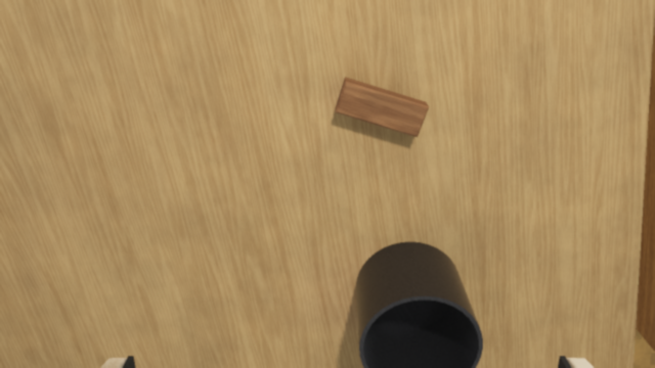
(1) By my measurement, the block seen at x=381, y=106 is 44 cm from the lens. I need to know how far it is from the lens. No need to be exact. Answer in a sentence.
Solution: It's 44 cm, as stated.
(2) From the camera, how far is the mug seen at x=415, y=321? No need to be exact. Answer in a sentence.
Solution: It's 54 cm away.
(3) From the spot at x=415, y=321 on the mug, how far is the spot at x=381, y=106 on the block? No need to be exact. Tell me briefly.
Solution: 23 cm
